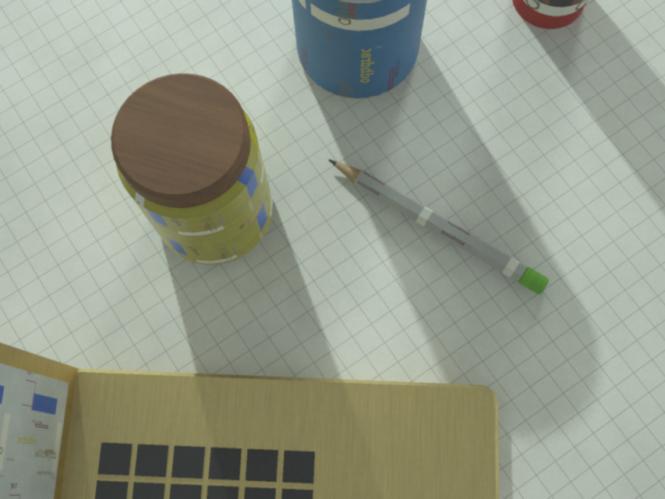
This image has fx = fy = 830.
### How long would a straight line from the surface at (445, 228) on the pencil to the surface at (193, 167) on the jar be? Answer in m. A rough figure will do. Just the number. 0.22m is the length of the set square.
0.16

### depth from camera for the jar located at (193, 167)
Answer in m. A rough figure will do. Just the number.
0.37

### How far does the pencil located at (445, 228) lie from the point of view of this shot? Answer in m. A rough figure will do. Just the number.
0.46

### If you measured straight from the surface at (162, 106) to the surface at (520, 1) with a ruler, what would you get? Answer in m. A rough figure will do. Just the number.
0.24

